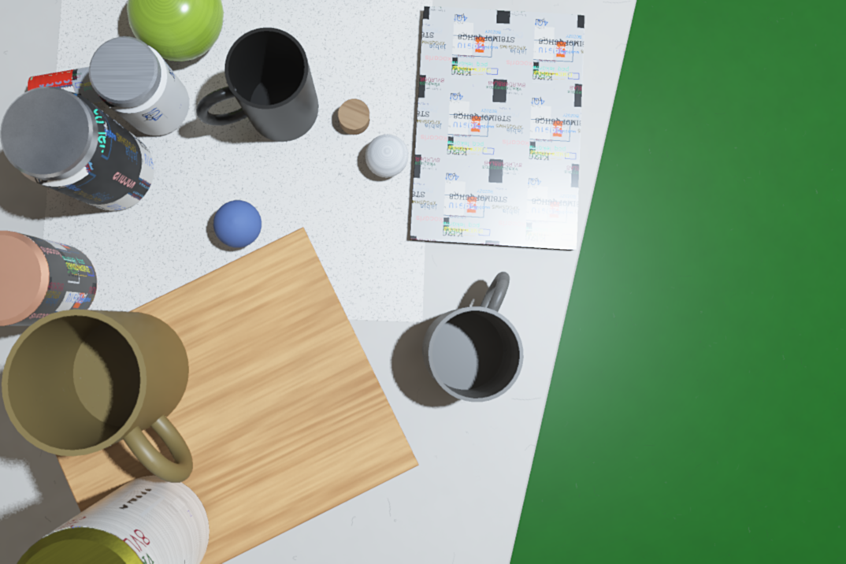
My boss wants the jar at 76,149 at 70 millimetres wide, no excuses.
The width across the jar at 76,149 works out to 69 millimetres.
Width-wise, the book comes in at 149 millimetres.
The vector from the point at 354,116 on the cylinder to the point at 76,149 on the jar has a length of 244 millimetres.
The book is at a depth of 685 millimetres.
